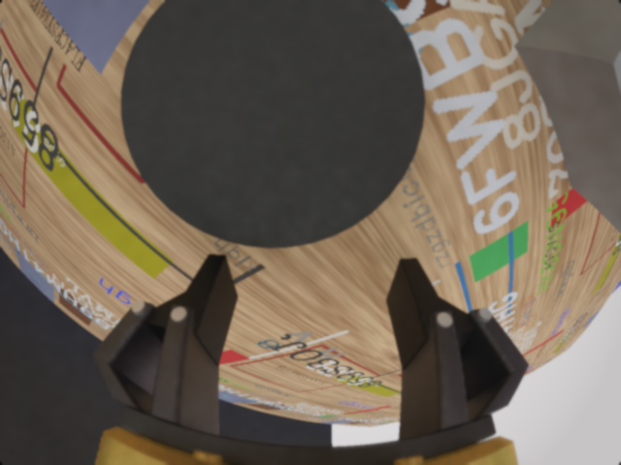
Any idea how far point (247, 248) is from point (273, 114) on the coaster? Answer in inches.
2.2 inches

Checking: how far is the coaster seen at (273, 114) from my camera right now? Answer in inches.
2.3 inches

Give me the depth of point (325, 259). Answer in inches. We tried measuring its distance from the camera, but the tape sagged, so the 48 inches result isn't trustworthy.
3.9 inches

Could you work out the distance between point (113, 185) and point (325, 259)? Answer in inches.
3.8 inches

